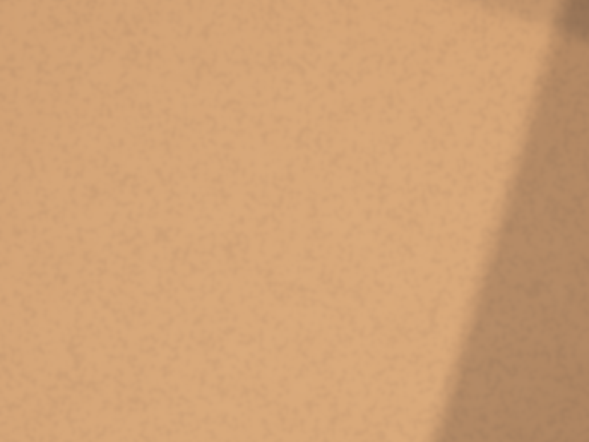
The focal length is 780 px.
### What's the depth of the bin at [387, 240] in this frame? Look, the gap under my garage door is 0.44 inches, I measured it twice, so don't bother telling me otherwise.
6.2 inches

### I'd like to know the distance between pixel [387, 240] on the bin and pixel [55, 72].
2.9 inches

